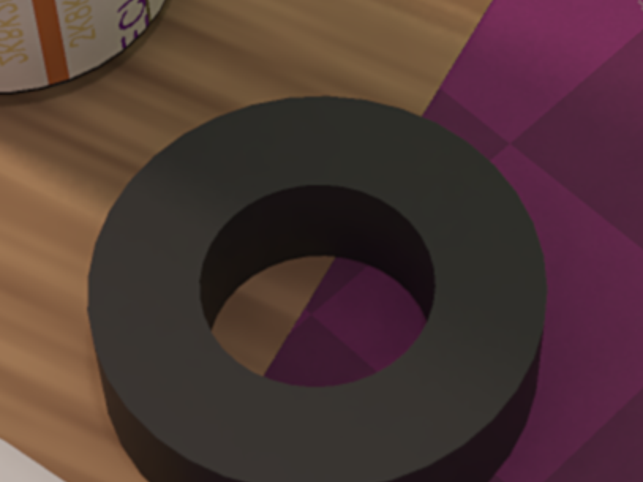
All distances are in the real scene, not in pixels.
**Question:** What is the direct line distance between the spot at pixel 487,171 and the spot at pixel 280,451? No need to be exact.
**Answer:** Roughly 2 inches.

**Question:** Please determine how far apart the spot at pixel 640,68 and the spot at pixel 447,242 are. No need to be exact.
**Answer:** Roughly 2 inches.

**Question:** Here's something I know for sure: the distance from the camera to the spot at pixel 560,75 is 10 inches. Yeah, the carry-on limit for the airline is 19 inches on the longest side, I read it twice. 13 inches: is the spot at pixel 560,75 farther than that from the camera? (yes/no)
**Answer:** No.

